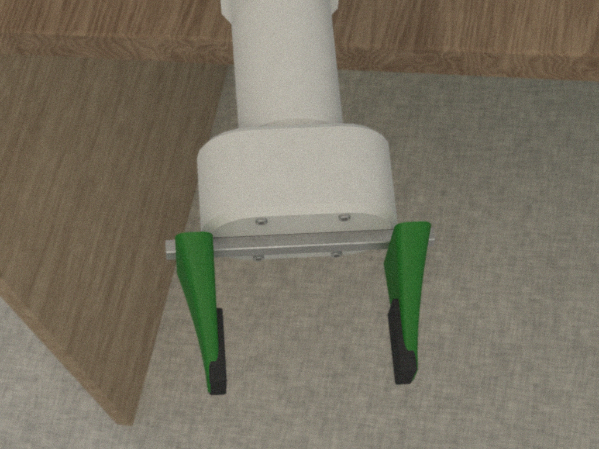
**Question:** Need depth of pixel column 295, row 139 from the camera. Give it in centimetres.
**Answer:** ~57.6 cm.

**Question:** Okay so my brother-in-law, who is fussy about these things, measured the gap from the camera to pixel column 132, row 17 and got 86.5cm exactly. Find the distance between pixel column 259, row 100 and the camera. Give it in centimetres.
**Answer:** ~56.6 cm.

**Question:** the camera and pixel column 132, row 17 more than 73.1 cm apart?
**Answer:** Yes.

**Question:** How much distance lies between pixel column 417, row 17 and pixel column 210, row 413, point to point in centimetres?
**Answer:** ~81.2 cm.

